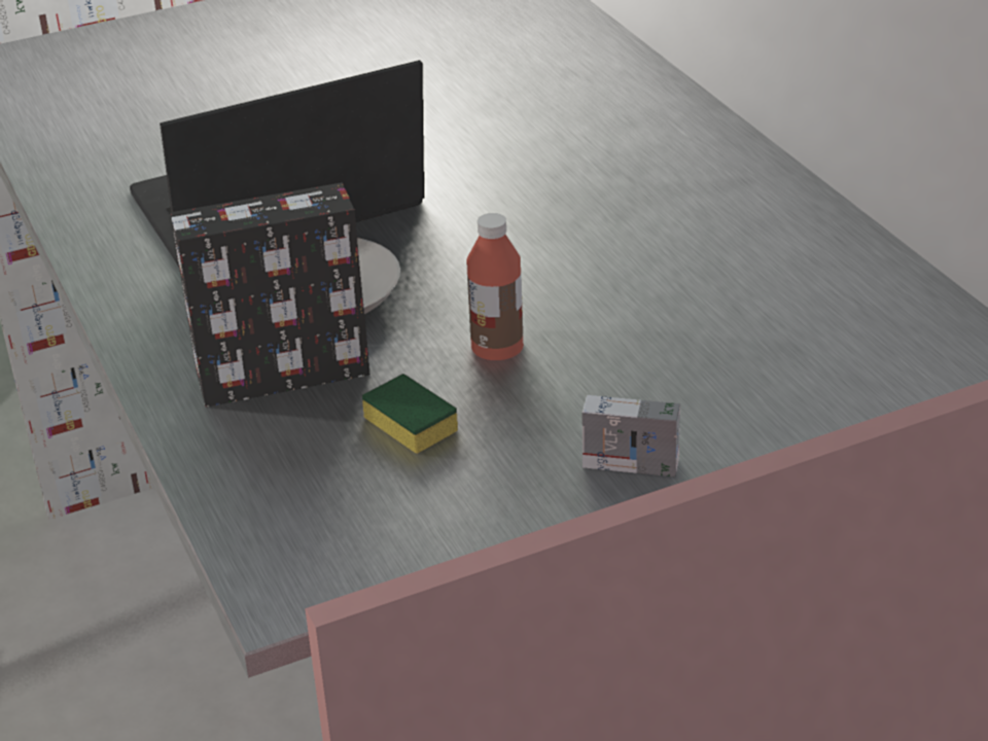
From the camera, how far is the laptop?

6.6ft

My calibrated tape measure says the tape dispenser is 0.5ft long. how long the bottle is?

0.5ft

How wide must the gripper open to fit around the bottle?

0.2ft

